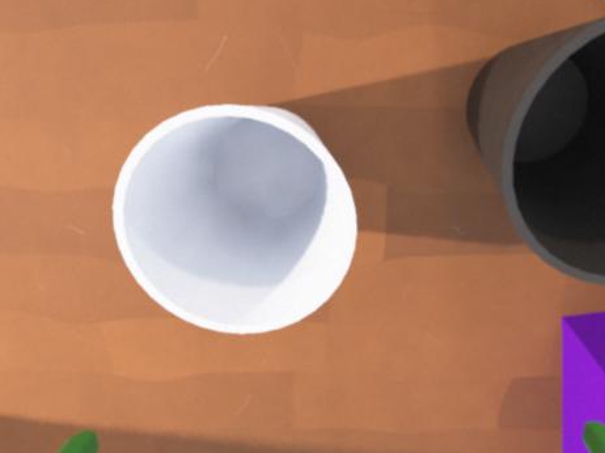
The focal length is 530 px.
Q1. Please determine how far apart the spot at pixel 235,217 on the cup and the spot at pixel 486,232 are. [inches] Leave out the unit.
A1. 4.9

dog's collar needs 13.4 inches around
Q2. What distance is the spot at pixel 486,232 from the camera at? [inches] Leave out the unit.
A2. 10.3

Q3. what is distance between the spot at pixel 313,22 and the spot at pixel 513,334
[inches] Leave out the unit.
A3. 7.5

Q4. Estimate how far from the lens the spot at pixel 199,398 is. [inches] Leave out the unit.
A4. 12.2

